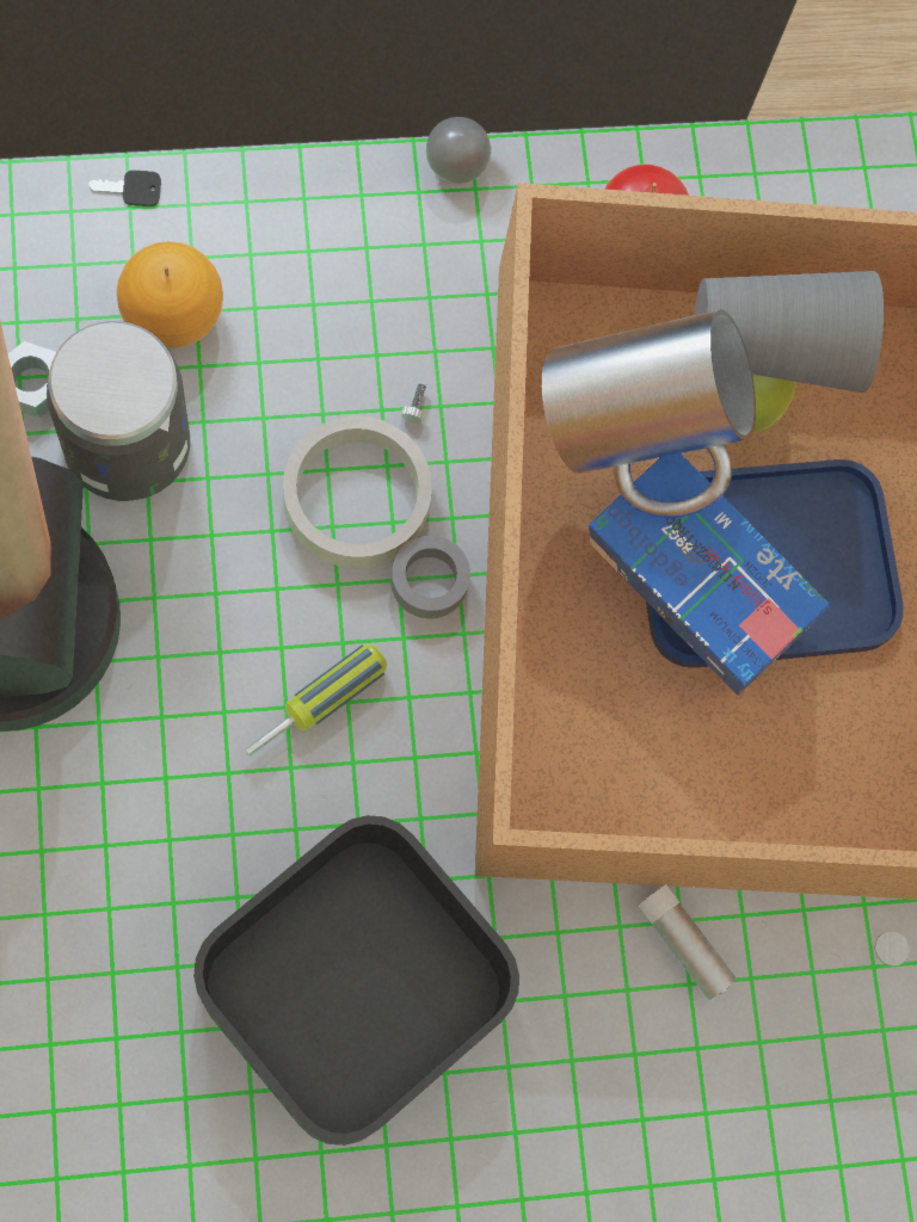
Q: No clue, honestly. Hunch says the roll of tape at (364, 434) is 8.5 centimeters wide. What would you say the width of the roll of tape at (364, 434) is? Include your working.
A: Distance from the camera ≈ 127.8 cm
Endpoints: (283, 492), (430, 492)
Apparent size = 430 - 283 = 147 px
Focal length ≈ 2060 px
True size = distance from the camera · apparent size / focal length = 127.8 · 147 / 2060 = 9.1 cm
